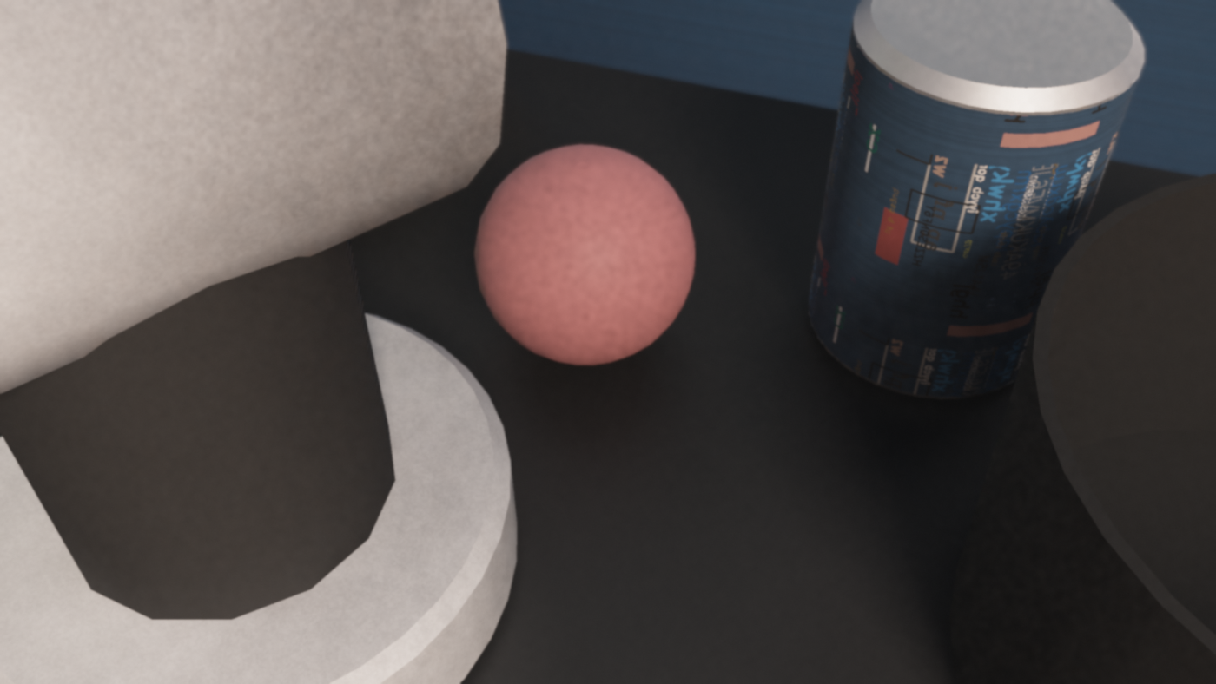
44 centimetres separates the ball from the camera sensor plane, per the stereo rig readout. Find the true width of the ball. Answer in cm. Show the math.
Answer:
Depth ~ 44.0 cm, as given
Endpoints: (507, 332), (662, 177)
Size in the image = sqrt((662 - 507)**2 + (332 - 177)**2) = 219 px
Focal length ~ 1150 px
Actual size = depth * size in the image / focal length = 44.0 * 219 / 1150 = 8.4 cm
